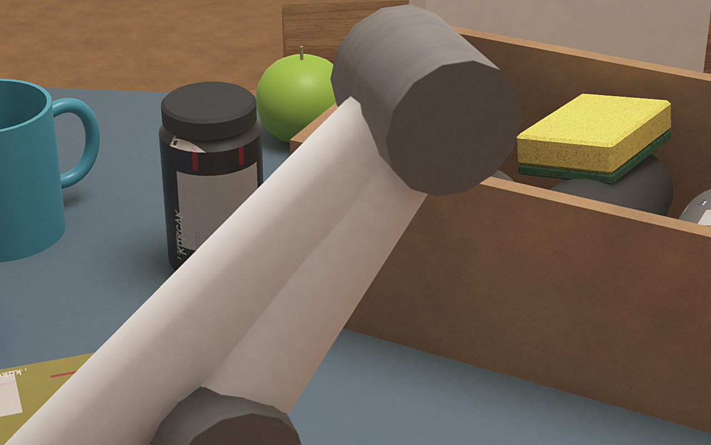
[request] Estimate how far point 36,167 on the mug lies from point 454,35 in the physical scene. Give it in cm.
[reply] about 46.6 centimeters
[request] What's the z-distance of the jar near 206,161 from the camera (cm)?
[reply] about 89.3 centimeters
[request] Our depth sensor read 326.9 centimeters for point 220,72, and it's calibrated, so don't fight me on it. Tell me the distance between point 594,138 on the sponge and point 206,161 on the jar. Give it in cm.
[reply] about 23.1 centimeters
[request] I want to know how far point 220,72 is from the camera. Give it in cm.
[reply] 326.9 centimeters
